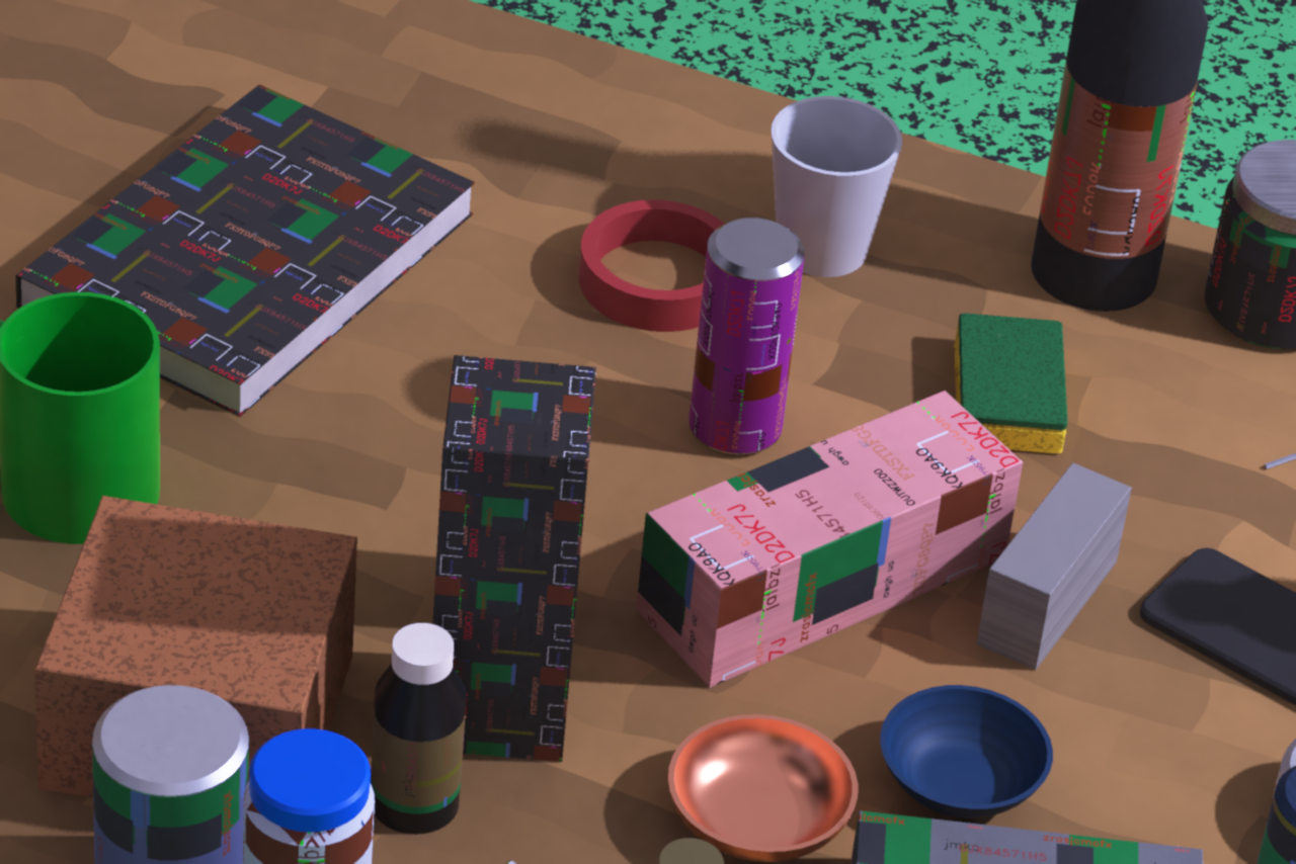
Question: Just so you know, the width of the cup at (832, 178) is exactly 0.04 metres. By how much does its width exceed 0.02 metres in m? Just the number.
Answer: 0.02

